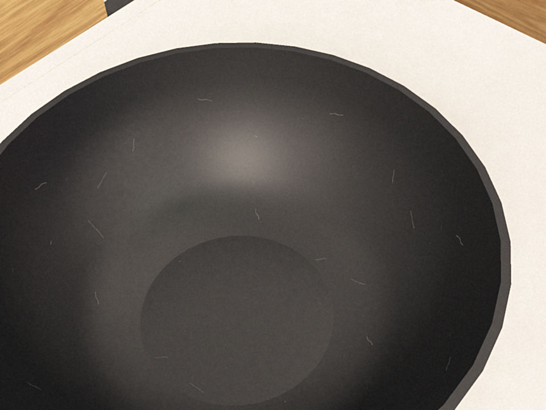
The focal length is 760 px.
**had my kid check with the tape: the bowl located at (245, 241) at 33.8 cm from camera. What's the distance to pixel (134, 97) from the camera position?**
approximately 32.7 cm

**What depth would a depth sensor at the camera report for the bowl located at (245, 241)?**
33.8 cm

